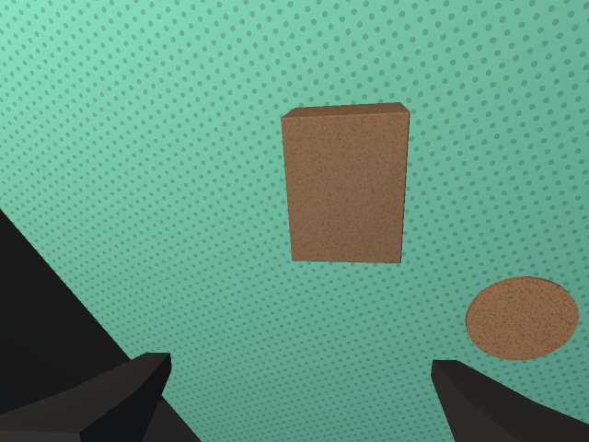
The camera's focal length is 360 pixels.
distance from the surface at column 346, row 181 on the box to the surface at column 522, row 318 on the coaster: 20 cm
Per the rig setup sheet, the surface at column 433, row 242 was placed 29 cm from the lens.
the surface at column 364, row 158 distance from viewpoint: 22 cm
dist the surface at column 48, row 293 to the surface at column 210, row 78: 165 cm
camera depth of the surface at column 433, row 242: 29 cm
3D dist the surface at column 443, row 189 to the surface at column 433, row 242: 5 cm
